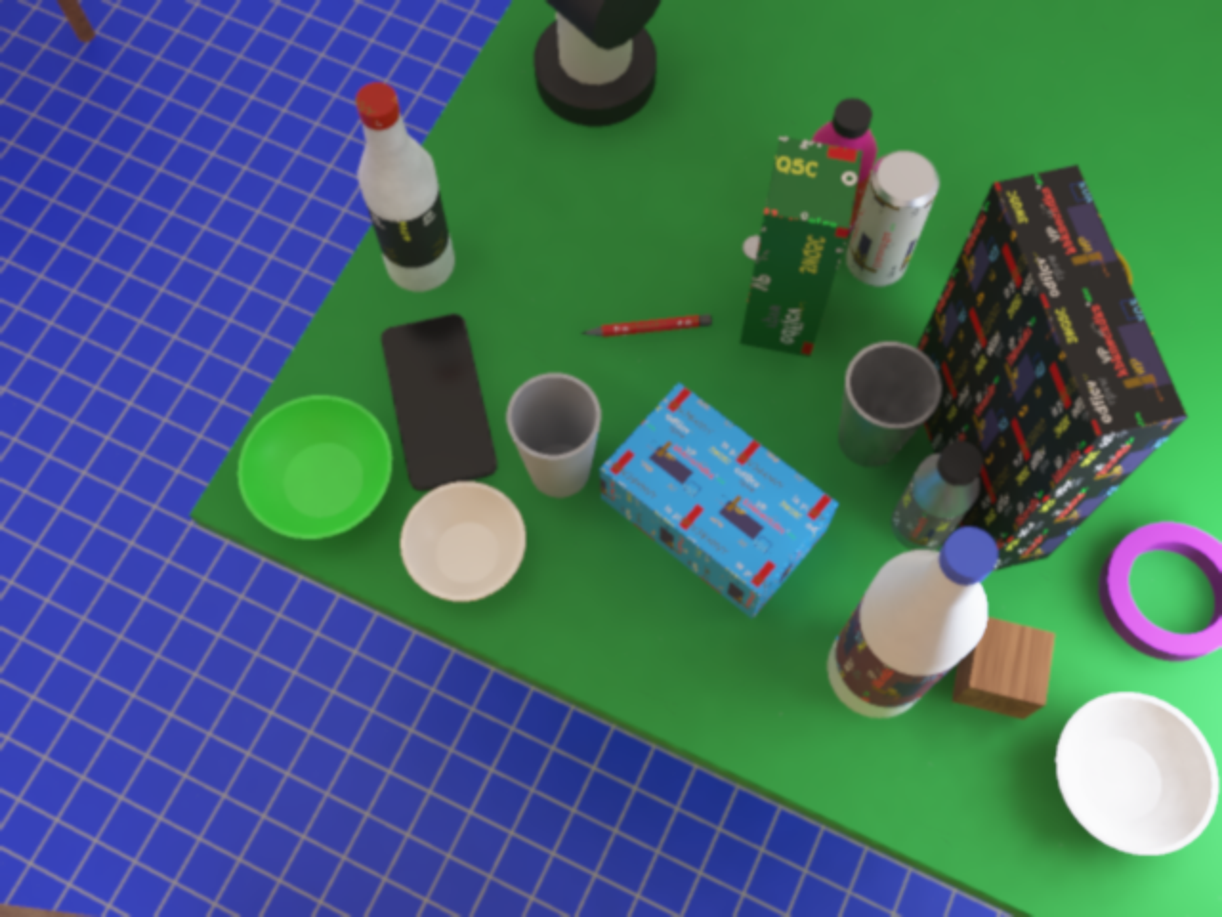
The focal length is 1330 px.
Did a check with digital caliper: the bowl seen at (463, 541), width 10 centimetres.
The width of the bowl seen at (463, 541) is 10 centimetres.
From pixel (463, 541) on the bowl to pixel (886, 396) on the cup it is 38 centimetres.
